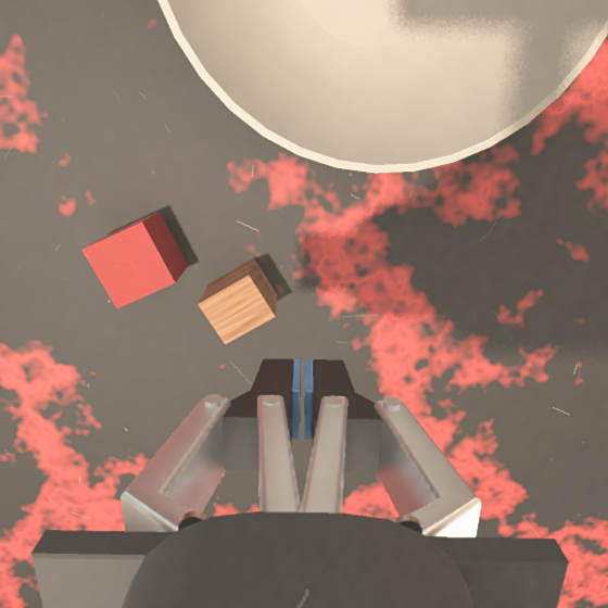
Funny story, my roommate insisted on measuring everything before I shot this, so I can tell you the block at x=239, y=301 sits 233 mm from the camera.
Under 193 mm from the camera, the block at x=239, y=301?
No.
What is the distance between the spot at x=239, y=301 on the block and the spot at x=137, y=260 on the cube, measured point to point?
Approx. 49 mm.
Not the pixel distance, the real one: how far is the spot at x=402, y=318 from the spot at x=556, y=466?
Approx. 140 mm.
